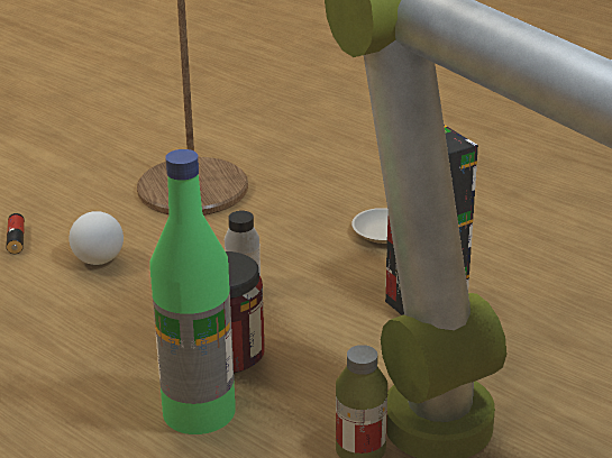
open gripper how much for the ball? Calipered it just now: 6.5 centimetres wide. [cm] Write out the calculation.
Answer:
Physical size = 6.5 cm (your figure)
There's nothing to calculate: the width is 6.5 cm.
